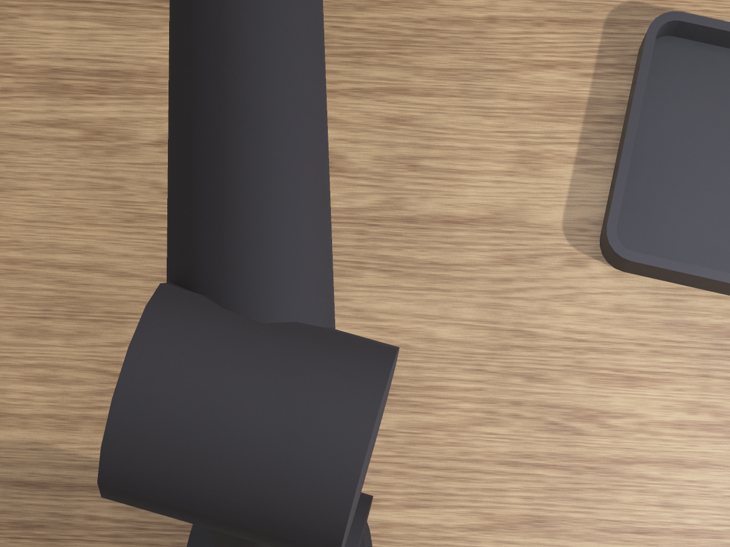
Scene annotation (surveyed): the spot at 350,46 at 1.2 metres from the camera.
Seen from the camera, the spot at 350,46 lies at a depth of 1.2 metres.
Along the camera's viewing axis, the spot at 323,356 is 0.63 metres out.
